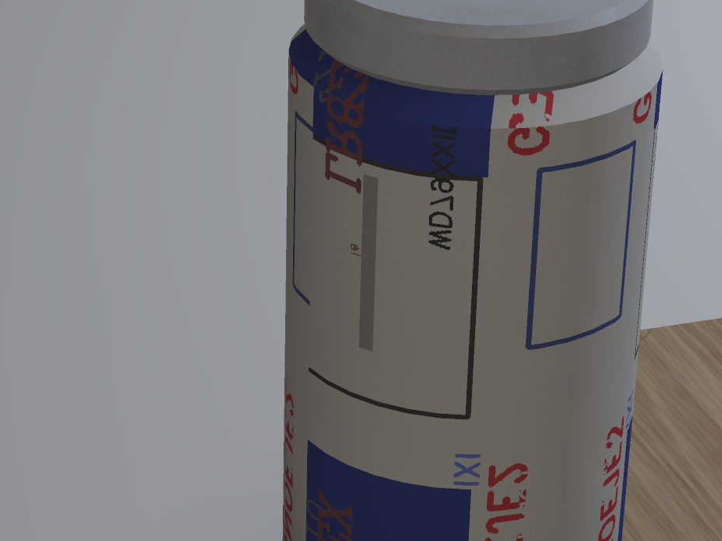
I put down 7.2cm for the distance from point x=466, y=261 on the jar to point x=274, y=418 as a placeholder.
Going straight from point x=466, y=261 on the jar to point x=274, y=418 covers 15.6cm.
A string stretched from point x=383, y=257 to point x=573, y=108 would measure 5cm.
